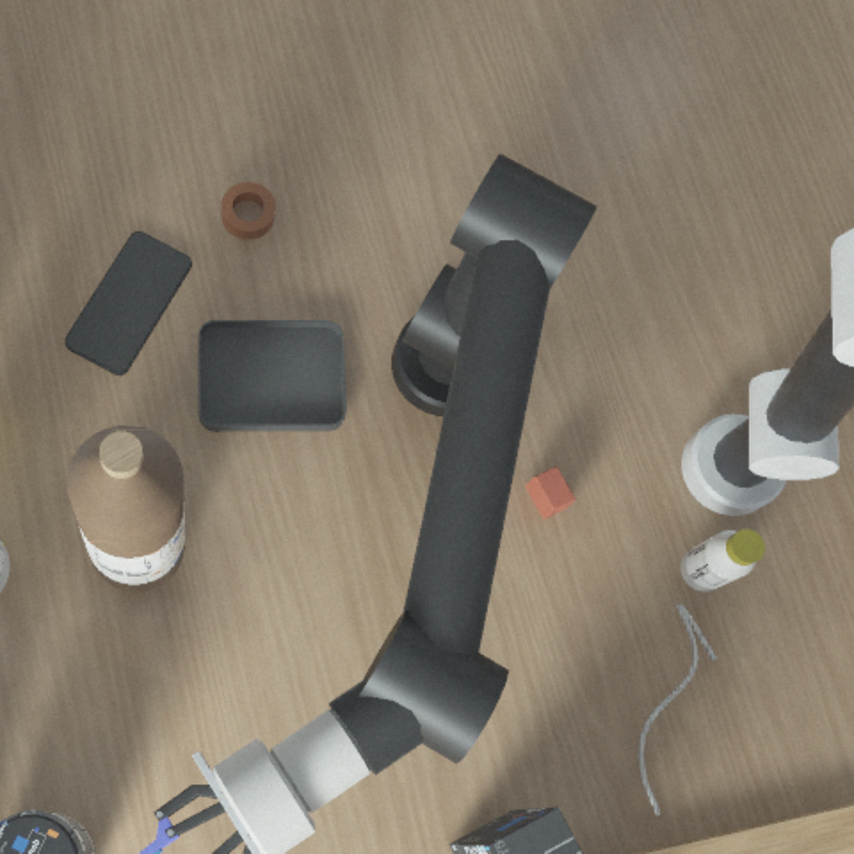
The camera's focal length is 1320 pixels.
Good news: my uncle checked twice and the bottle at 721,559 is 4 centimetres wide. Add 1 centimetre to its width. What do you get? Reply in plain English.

Going by the figure you gave, it's 5 centimetres.

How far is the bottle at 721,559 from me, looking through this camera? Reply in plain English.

The depth of the bottle at 721,559 is 116.3 centimetres.

